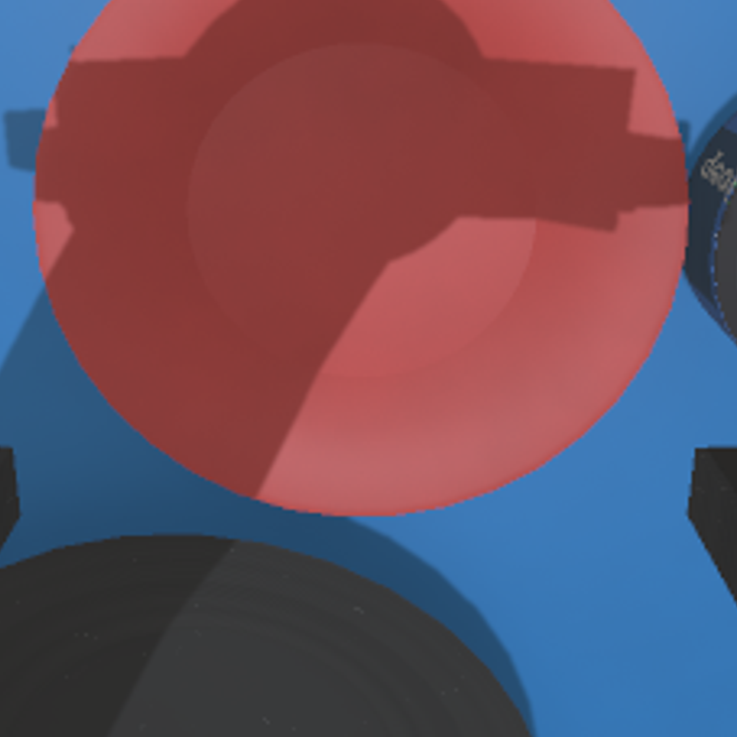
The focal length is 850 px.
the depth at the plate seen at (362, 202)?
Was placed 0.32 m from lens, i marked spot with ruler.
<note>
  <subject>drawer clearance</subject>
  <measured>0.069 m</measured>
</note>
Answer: 0.32 m
